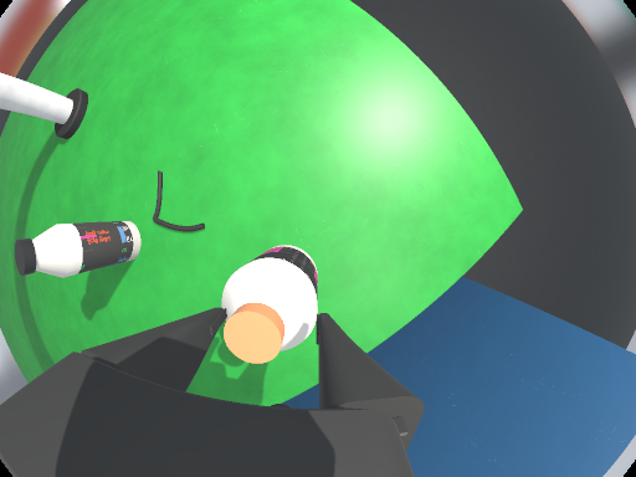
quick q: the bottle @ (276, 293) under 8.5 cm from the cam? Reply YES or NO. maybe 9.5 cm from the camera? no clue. NO.
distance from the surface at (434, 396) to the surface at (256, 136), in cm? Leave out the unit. 50.9
